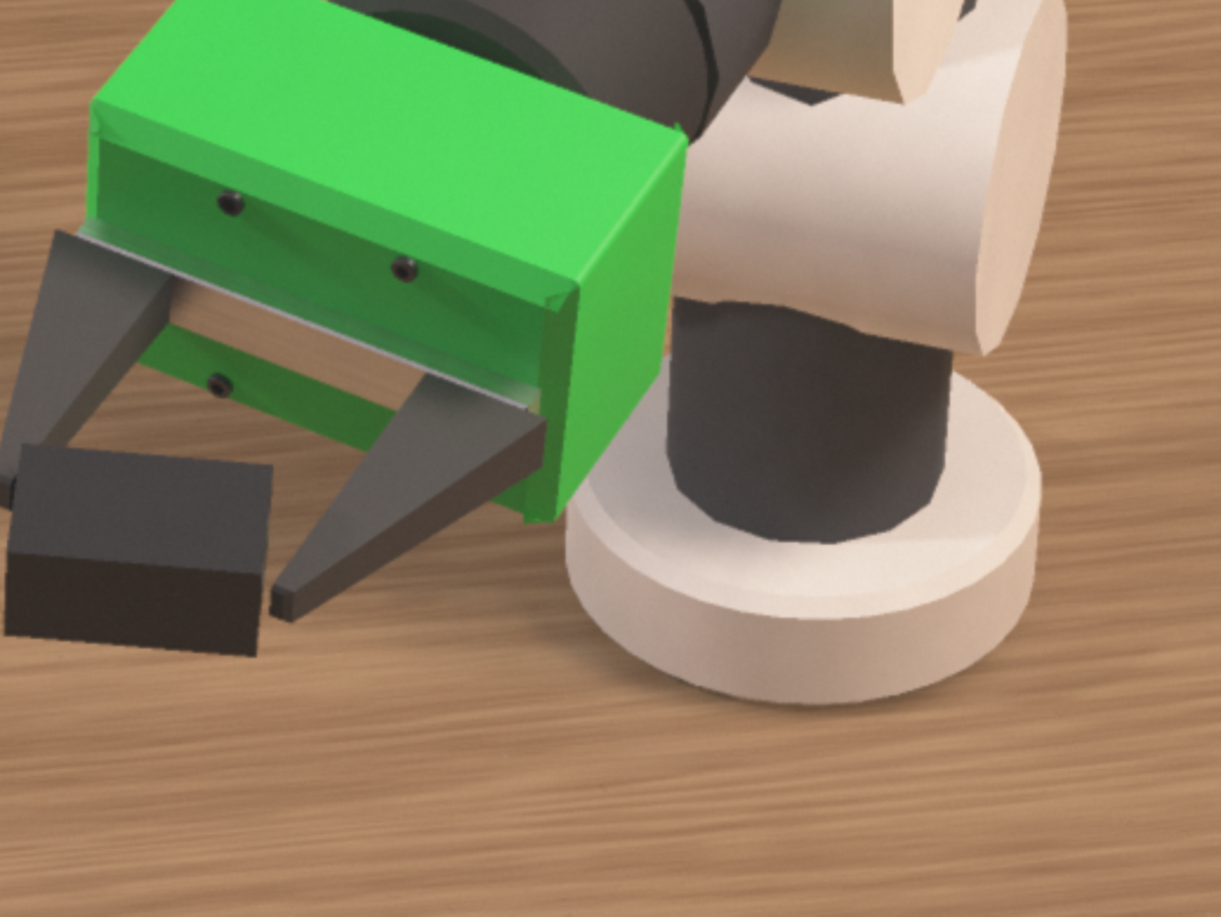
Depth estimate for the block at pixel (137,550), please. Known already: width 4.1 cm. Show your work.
Physical span = 4.1 cm, as given
Edges: (7, 539), (265, 561)
Span in pixels = sqrt((265 - 7)^2 + (561 - 539)^2) = 259 px
Focal length: about 6730 px
Depth = focal length * physical span / span in pixels = 6730 * 4.1 / 259 = 106.5 cm
